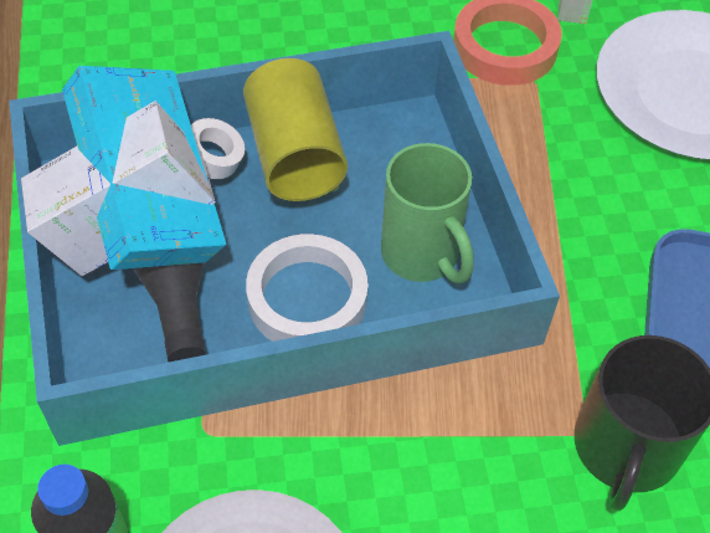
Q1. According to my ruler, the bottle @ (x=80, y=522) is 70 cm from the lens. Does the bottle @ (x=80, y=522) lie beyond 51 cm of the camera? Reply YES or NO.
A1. YES

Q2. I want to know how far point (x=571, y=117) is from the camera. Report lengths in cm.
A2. 103.7

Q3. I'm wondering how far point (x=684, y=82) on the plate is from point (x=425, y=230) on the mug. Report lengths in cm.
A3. 37.2

